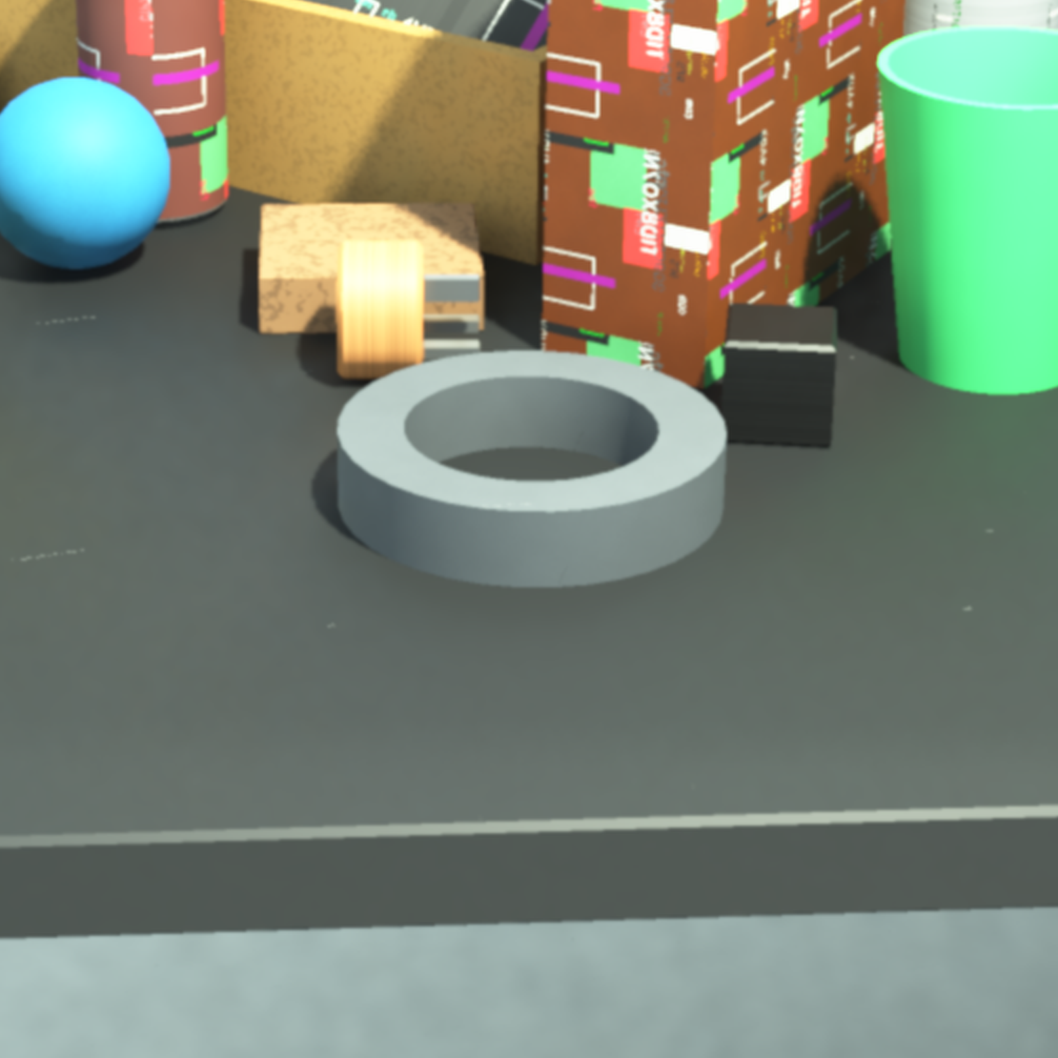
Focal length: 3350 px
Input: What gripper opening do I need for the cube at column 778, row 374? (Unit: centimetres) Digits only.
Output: 3.4
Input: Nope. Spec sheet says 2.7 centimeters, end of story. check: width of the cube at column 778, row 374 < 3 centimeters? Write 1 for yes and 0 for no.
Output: 1
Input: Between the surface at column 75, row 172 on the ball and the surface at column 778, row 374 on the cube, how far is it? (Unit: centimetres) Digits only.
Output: 20.9
